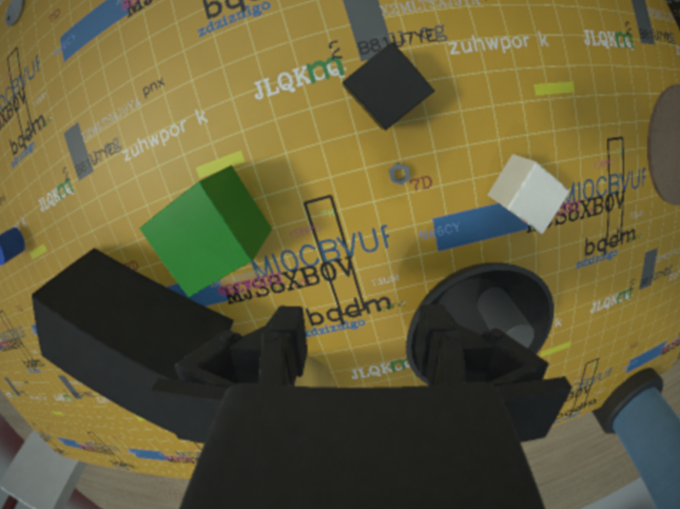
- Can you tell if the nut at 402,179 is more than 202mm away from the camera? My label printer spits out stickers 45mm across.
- no
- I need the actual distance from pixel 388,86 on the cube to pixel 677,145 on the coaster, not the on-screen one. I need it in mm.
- The distance is about 219mm.
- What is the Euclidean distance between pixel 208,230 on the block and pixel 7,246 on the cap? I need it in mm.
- That's roughly 208mm.
